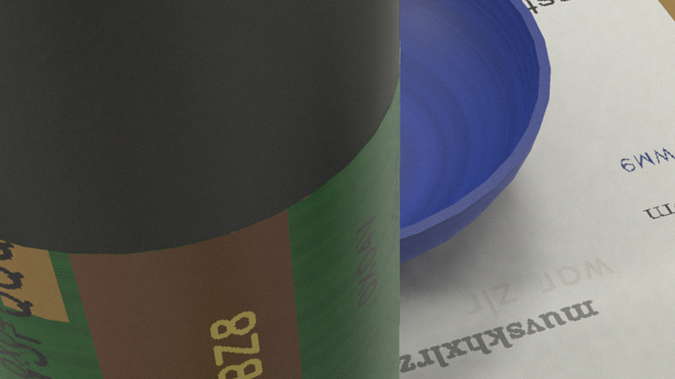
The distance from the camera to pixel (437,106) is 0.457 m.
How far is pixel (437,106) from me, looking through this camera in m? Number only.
0.457
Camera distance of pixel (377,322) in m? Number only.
0.248
